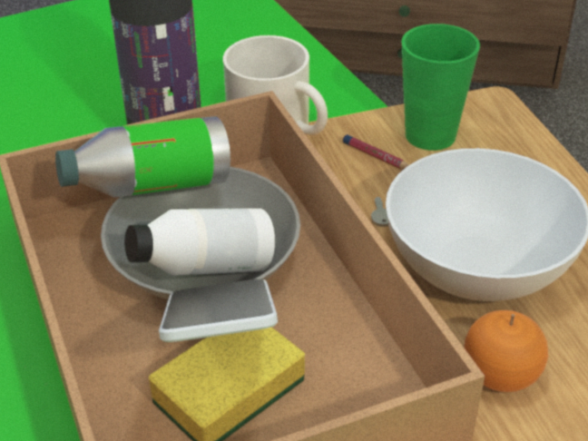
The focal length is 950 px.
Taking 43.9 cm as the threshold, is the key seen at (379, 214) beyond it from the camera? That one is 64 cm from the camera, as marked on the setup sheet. Yep
